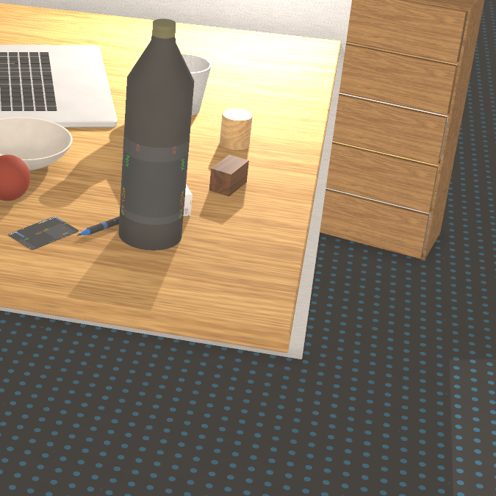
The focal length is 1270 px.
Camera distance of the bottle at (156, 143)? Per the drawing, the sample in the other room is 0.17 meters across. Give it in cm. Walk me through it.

Real span ≈ 8.5 cm
Edges: (124, 132), (189, 136)
Apparent span = √((189 − 124)² + (136 − 132)²) = 65 px
Distance = focal length × real span ÷ apparent span = 1270 × 8.5 ÷ 65 = 166.1 cm
